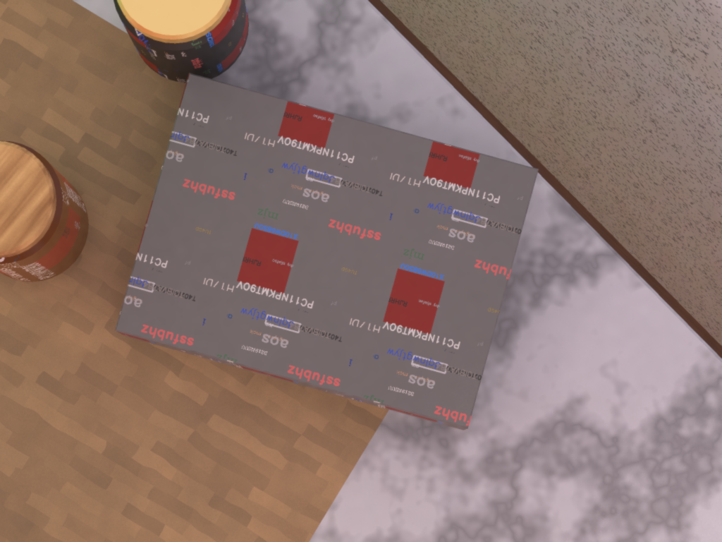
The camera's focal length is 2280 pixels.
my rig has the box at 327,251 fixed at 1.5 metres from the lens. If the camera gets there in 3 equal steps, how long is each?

0.5 metres

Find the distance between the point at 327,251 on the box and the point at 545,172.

0.98 metres

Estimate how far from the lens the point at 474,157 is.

1.51 metres

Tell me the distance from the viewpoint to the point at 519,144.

2.45 metres

